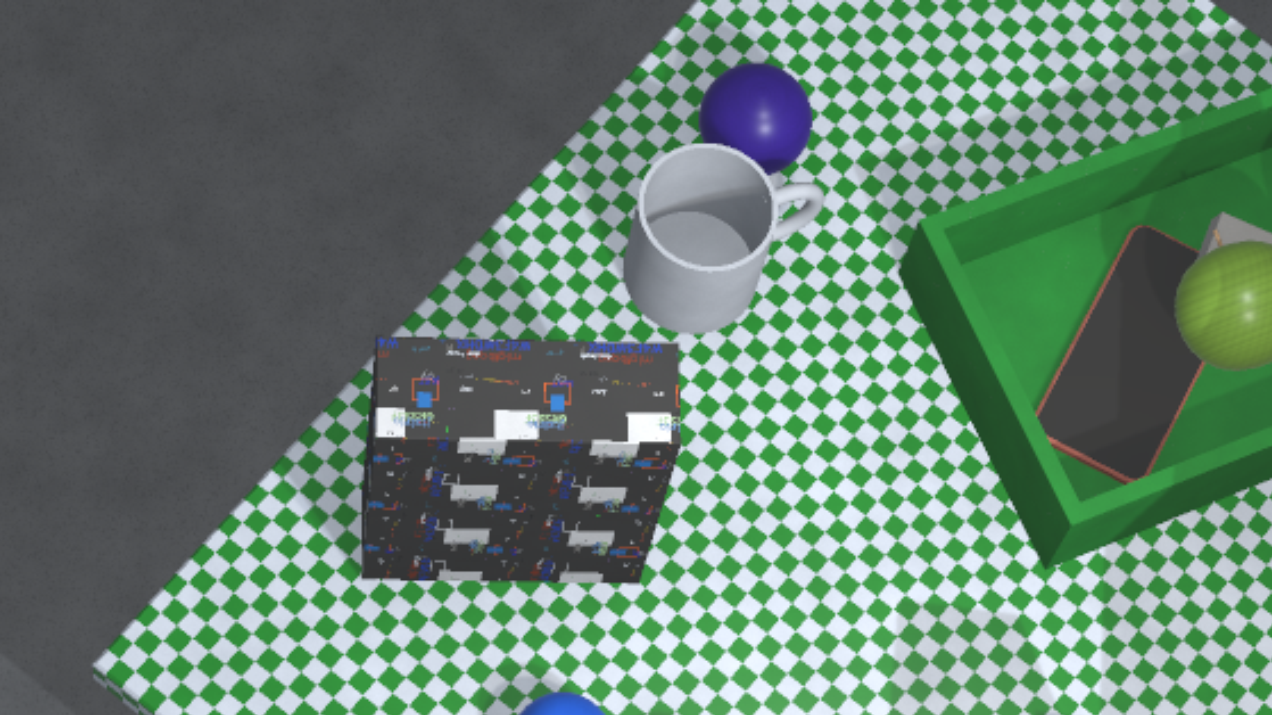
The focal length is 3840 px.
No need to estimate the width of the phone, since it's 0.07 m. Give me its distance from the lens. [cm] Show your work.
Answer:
True span ~ 7.0 cm (your figure)
Endpoints: (1082, 326), (1193, 384)
Span in the image = sqrt((1193 - 1082)**2 + (384 - 326)**2) = 125 px
Depth = focal length * true span / span in the image = 3840 * 7.0 / 125 = 215.0 cm
